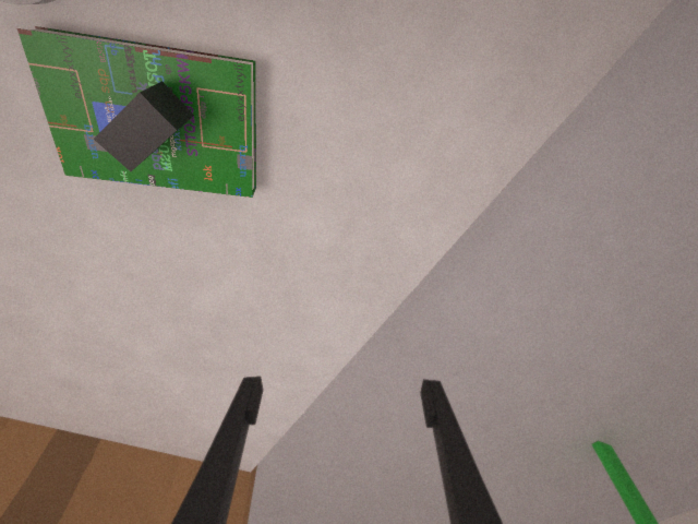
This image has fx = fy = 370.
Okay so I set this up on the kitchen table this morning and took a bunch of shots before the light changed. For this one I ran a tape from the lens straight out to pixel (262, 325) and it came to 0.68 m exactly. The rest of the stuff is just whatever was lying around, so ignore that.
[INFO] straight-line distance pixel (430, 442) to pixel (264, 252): 3.268 m
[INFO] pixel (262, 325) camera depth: 0.68 m
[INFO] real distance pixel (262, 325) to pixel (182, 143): 0.353 m
